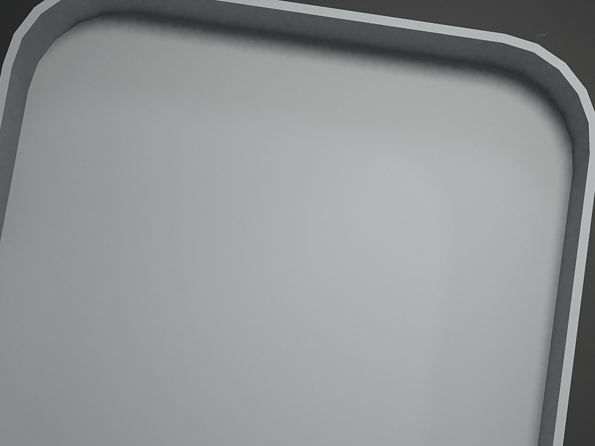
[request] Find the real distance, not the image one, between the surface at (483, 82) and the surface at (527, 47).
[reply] Approximately 33 millimetres.
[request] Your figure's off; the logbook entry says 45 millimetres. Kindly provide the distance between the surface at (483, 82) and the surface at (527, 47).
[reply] 45 millimetres
